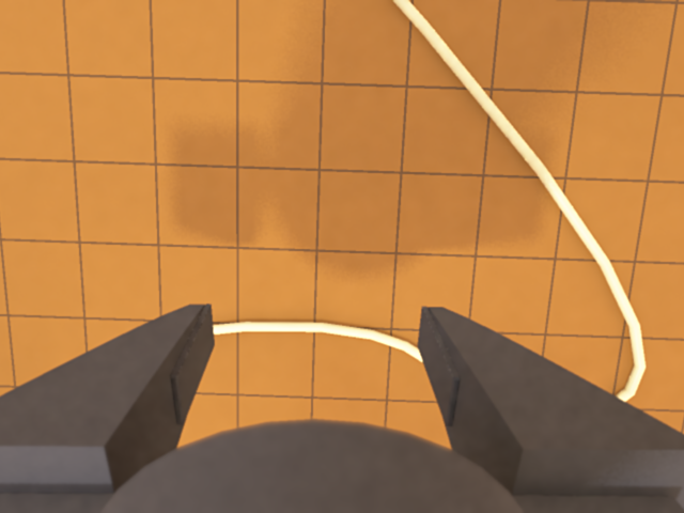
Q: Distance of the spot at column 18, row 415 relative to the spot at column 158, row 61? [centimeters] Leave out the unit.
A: 12.2
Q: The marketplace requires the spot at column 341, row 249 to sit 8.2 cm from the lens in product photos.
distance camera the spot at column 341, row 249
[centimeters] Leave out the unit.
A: 16
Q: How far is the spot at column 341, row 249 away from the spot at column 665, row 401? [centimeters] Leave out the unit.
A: 13.6
